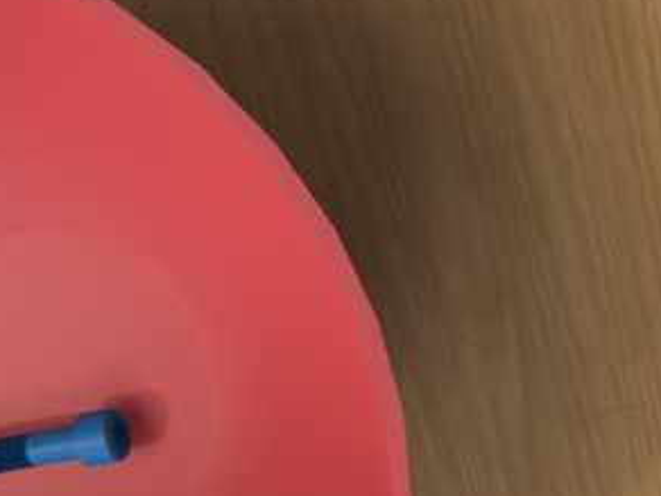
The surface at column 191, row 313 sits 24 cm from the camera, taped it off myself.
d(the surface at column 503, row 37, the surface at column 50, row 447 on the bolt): 13 cm.
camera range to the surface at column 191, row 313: 24 cm.
